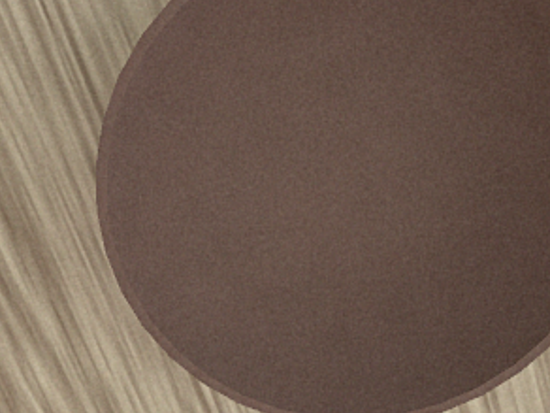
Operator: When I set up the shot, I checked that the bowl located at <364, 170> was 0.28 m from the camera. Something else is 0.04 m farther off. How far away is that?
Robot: 0.32 m
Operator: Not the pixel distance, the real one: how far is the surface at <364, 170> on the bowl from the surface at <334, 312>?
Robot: 0.044 m
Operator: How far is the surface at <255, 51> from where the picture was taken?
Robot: 0.264 m
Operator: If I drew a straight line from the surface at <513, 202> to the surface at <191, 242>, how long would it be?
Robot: 0.093 m
